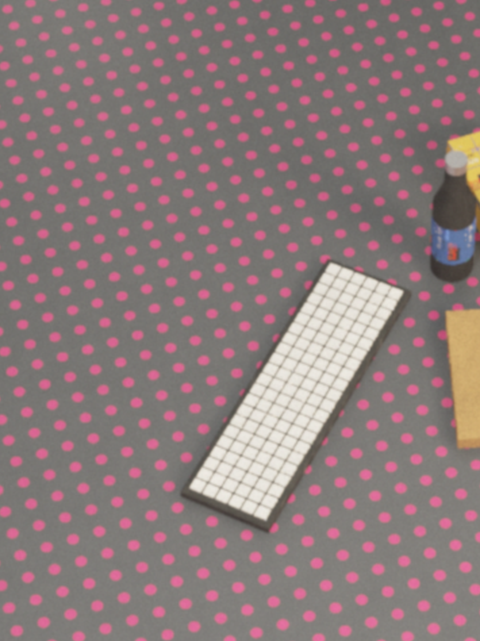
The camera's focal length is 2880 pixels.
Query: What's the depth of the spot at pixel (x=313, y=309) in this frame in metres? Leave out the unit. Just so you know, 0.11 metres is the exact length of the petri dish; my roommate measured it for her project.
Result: 3.96
